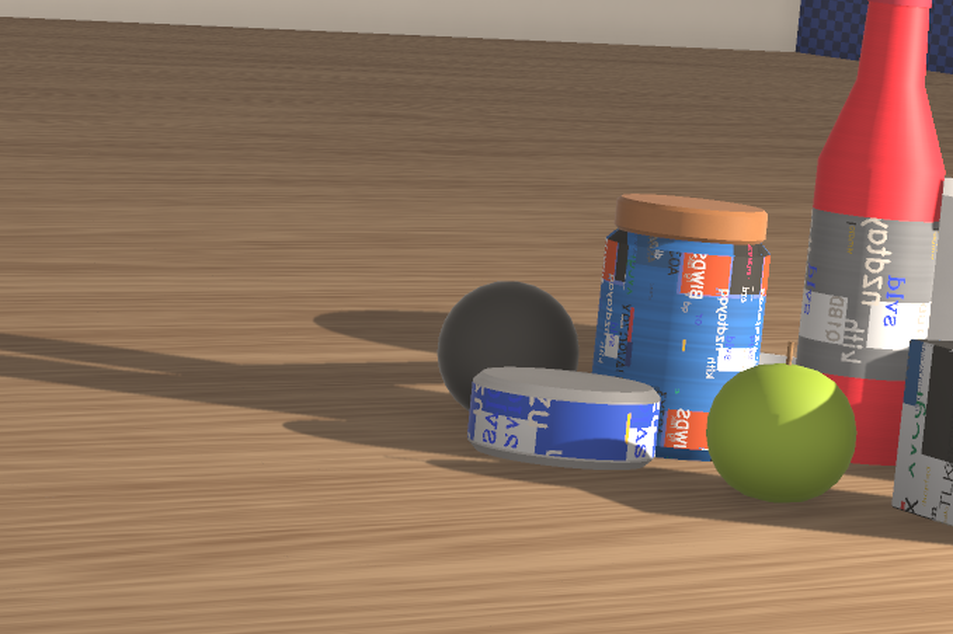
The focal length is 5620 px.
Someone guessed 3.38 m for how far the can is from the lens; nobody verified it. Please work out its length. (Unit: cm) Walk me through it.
Depth ≈ 250.8 cm
Endpoints: (471, 409), (656, 428)
Span in the image = √((656 − 471)² + (428 − 409)²) = 186 px
Physical span = depth × span in the image ÷ focal length = 250.8 × 186 ÷ 5620 = 8.3 cm
